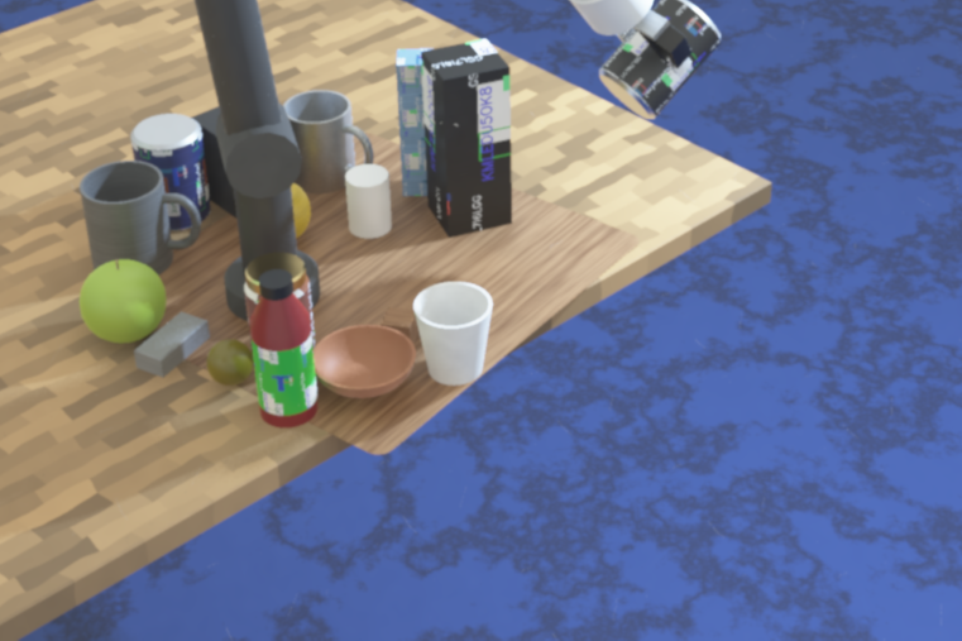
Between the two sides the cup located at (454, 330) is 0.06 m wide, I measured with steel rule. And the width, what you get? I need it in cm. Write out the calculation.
Physical span = 6.0 cm (given)
So the width is 6.0 cm.
